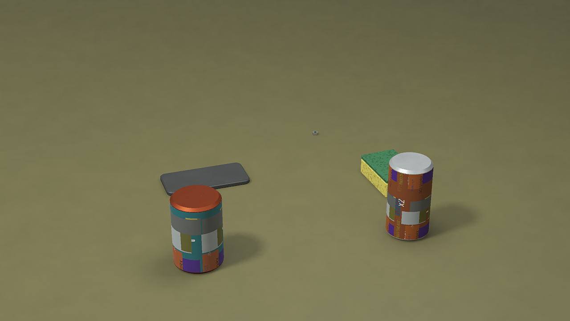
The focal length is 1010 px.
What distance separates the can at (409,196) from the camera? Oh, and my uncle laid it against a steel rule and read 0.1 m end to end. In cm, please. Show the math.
Actual size ≈ 10.0 cm (as stated)
Endpoints: (405, 240), (412, 152)
Apparent size = √((412 - 405)² + (240 - 152)²) = 88 px
Distance from the camera = focal length × actual size / apparent size = 1010 × 10.0 / 88 = 114.8 cm
